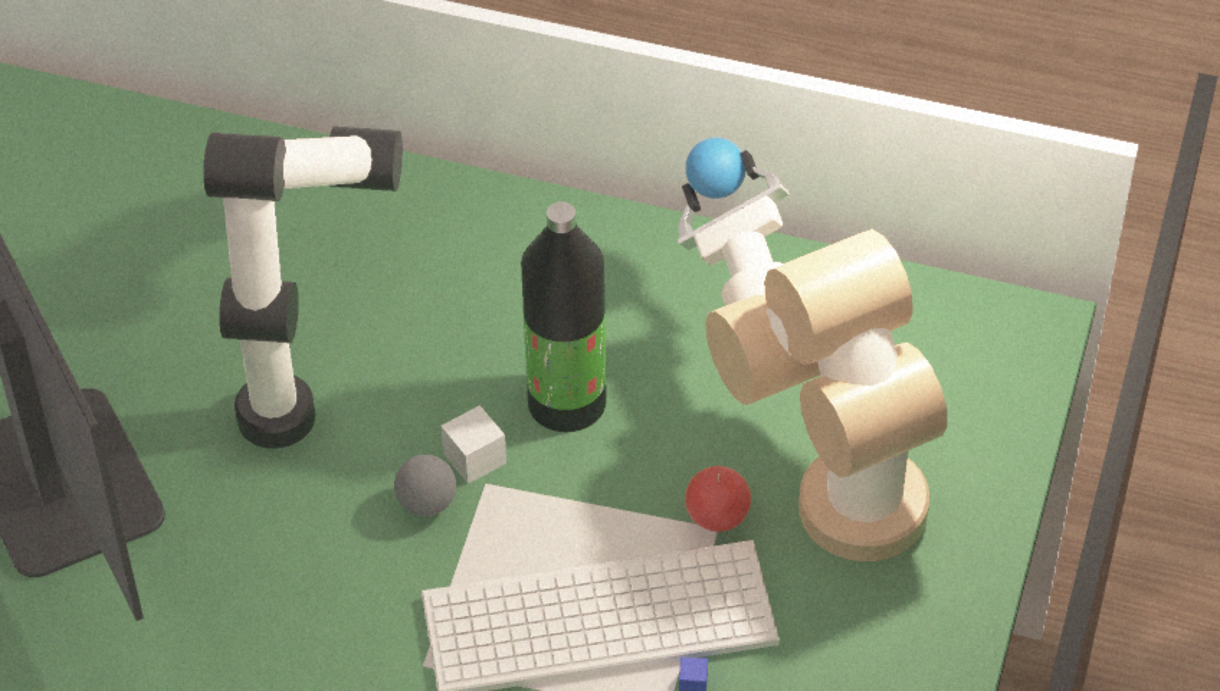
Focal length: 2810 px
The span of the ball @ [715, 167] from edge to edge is 0.06 m.
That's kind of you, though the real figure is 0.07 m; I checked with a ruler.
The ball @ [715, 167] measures 0.07 m across.
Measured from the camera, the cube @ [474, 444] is 3.41 m away.
